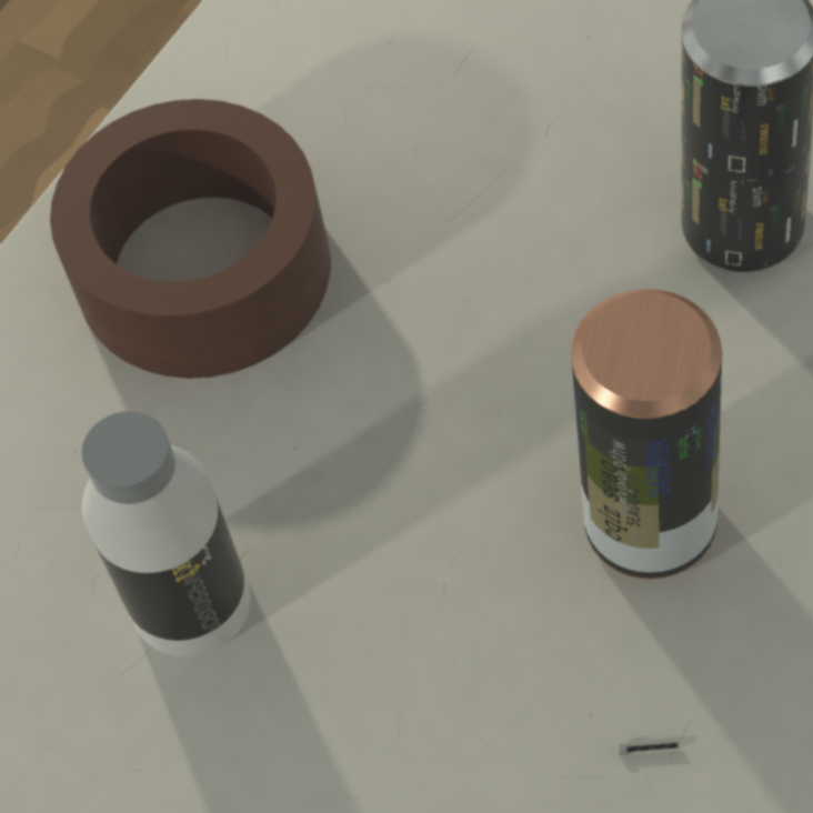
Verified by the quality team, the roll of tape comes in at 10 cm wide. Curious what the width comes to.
10 cm
